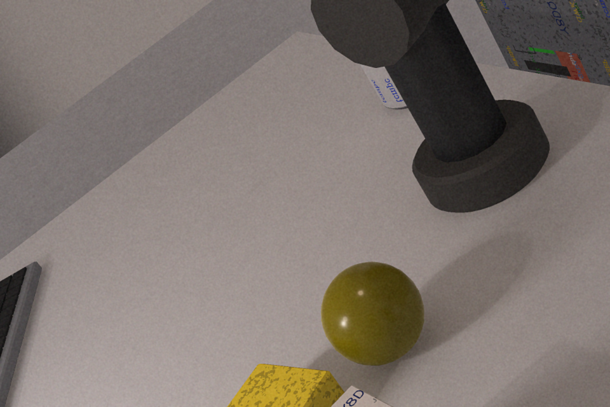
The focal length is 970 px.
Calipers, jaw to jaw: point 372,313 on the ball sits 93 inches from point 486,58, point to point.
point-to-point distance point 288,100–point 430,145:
15 inches
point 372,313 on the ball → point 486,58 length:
93 inches
